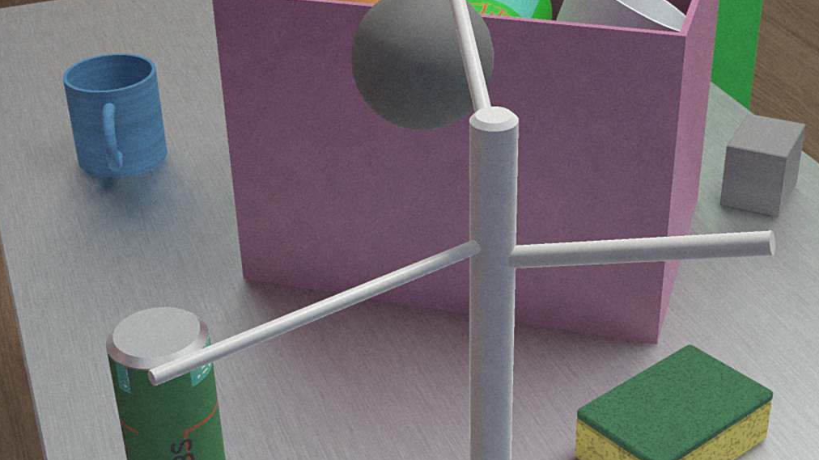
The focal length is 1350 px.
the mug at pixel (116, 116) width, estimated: 2.9 in
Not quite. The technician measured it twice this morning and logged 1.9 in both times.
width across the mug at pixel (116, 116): 1.9 in
